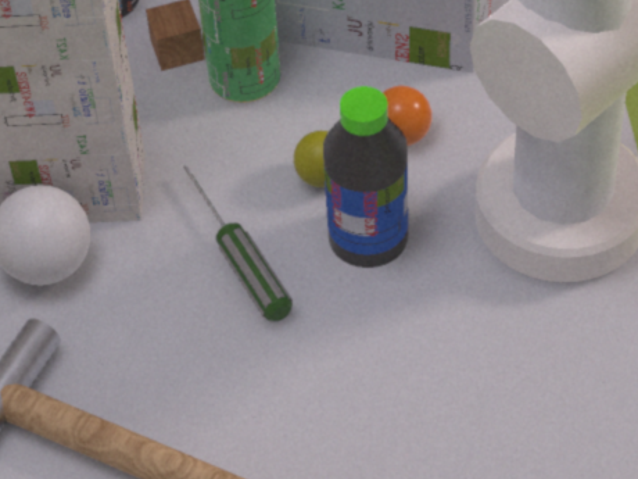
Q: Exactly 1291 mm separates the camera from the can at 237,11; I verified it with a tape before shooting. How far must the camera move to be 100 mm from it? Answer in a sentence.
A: That would be 1191 mm.
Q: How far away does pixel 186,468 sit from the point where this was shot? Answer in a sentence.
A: The depth of pixel 186,468 is 1154 mm.
